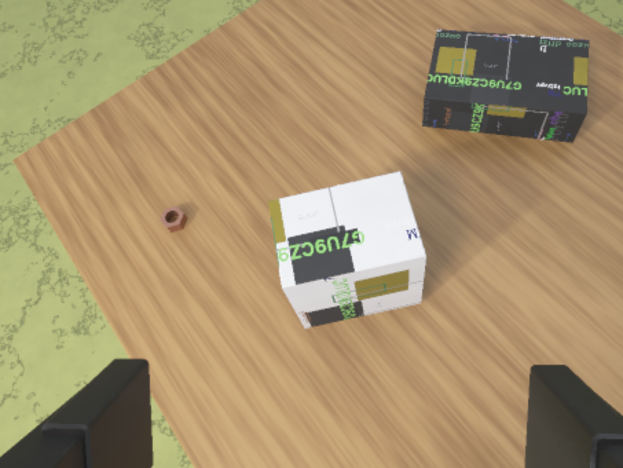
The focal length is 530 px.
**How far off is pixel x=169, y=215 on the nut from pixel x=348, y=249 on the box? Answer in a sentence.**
A string stretched from pixel x=348, y=249 on the box to pixel x=169, y=215 on the nut would measure 205 mm.

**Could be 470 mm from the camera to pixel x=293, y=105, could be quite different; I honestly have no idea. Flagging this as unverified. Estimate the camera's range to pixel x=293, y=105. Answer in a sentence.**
Seen from the camera, pixel x=293, y=105 lies at a depth of 517 mm.

